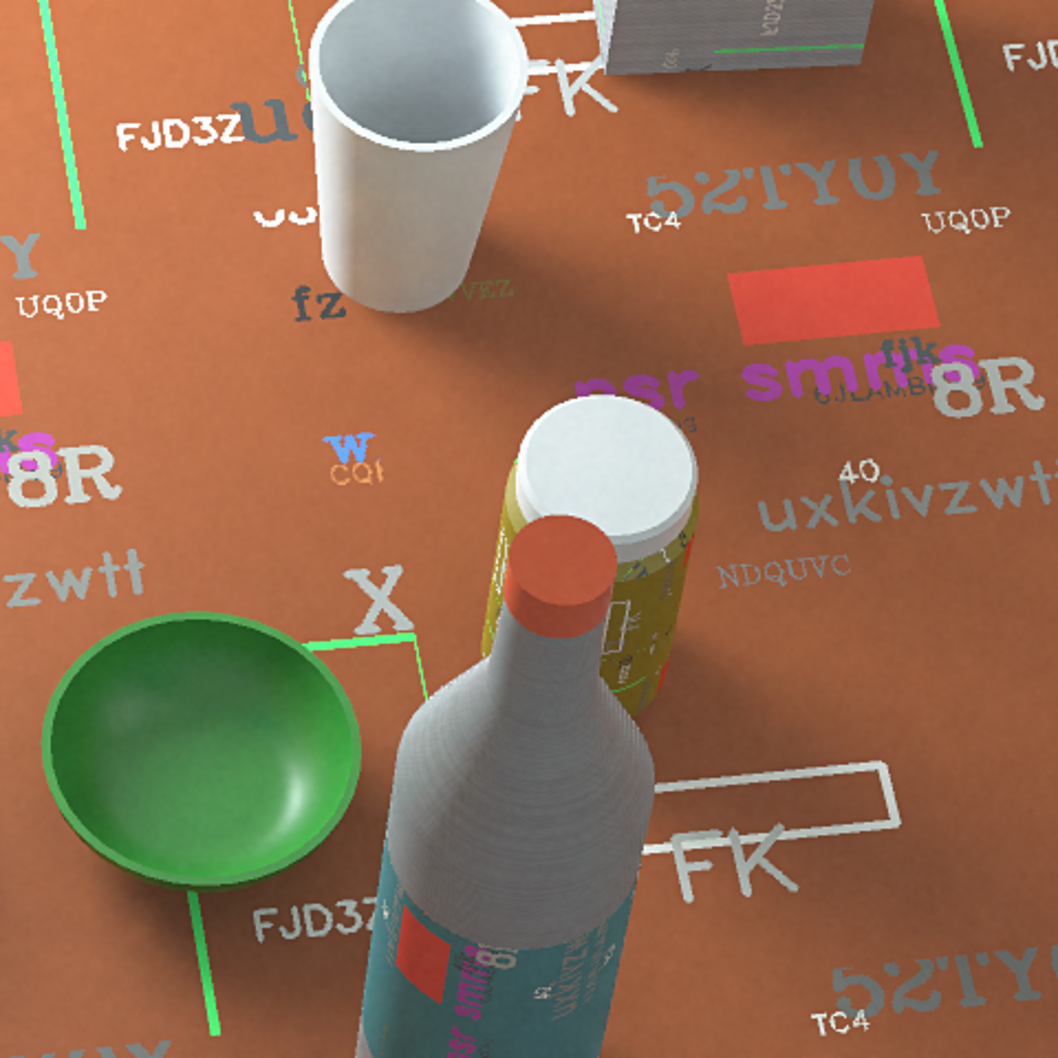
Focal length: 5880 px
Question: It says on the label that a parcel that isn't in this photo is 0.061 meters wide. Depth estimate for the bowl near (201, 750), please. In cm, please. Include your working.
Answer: True span ~ 10.3 cm
Endpoints: (42, 751), (360, 751)
Apparent span = 360 - 42 = 318 px
Depth = focal length * true span / apparent span = 5880 * 10.3 / 318 = 190.5 cm
